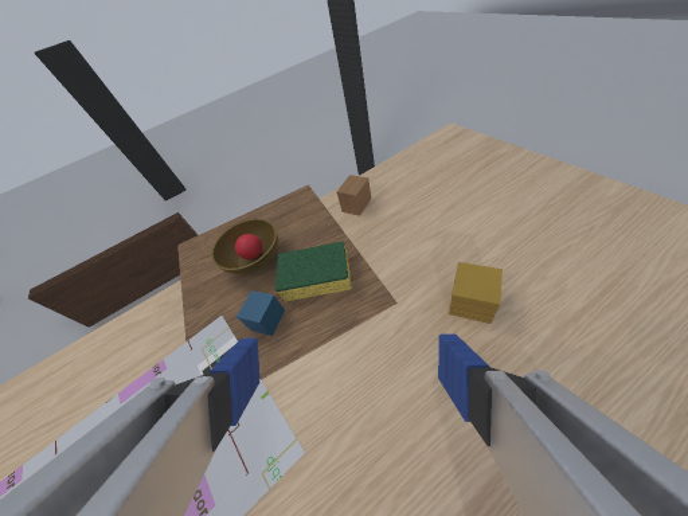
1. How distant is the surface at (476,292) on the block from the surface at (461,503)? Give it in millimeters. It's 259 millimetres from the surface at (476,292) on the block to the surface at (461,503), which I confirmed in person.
Between the surface at (476,292) on the block and the surface at (461,503), the distance is 259 millimetres.
